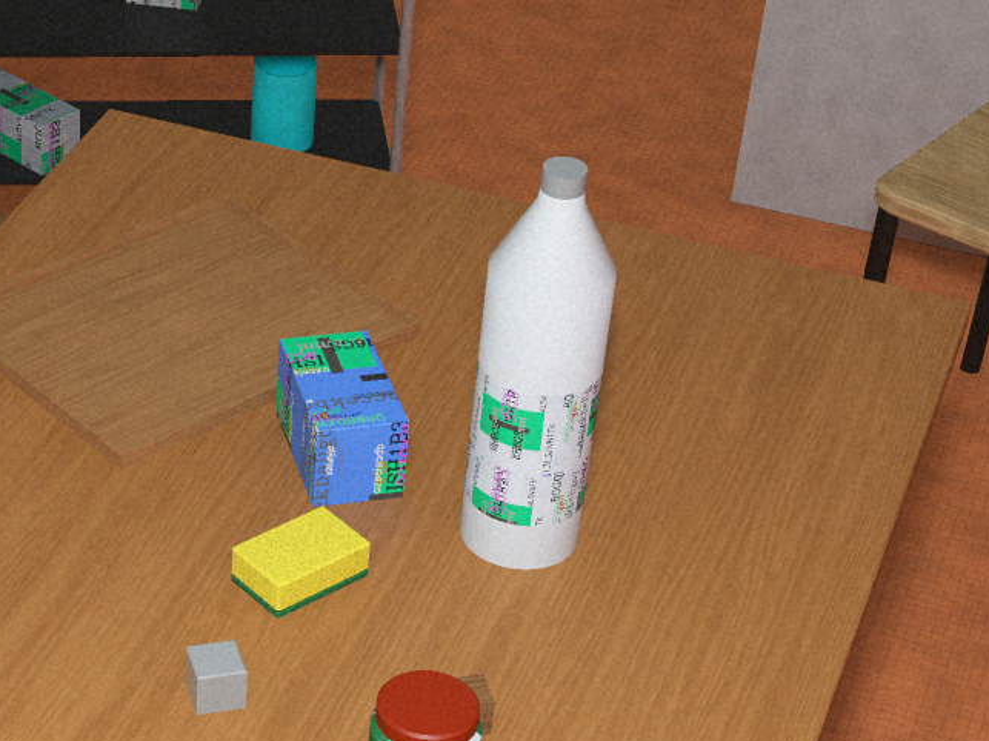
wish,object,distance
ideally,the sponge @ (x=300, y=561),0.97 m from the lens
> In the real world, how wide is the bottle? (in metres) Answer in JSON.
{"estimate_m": 0.08}
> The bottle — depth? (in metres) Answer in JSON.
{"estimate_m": 1.74}
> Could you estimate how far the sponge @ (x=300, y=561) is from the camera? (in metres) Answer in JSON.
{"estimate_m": 1.8}
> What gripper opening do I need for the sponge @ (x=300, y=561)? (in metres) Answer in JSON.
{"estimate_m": 0.06}
